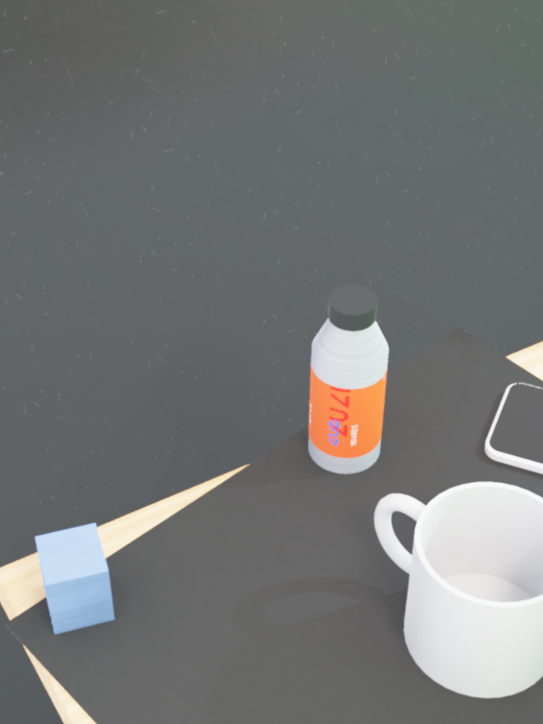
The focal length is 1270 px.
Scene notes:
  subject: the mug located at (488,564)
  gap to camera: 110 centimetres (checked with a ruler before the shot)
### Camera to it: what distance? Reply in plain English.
The stated value is 110 centimetres.

